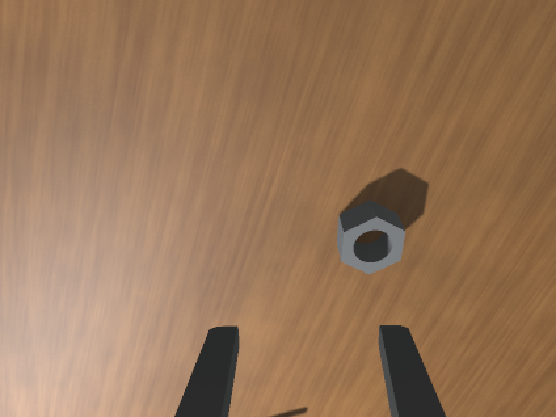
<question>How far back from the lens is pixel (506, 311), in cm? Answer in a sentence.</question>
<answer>Pixel (506, 311) sits 31.1 centimeters from the camera.</answer>
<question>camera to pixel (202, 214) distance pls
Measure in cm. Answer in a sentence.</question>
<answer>The depth of pixel (202, 214) is 26.4 centimeters.</answer>
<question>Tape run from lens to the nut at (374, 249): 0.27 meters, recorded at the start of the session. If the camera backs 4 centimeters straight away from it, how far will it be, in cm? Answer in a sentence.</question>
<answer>It works out to 31 centimeters.</answer>
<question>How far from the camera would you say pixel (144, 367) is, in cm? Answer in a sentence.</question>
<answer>The depth at pixel (144, 367) is 32 centimeters.</answer>
